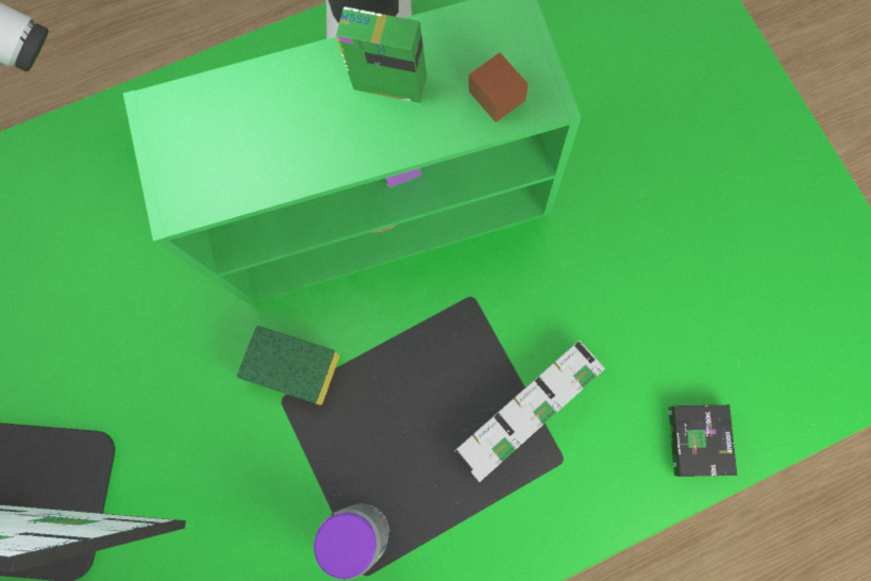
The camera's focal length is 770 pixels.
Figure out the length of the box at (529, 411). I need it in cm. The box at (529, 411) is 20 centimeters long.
20
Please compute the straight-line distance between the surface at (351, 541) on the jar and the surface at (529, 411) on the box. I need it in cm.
25
